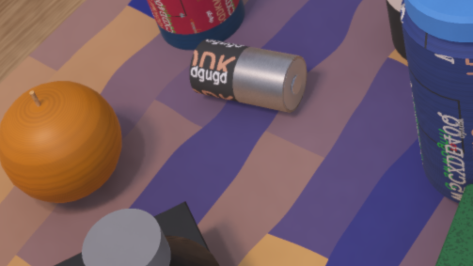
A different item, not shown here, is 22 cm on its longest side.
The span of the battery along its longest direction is 7 cm.
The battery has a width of 3 cm.
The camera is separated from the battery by 53 cm.
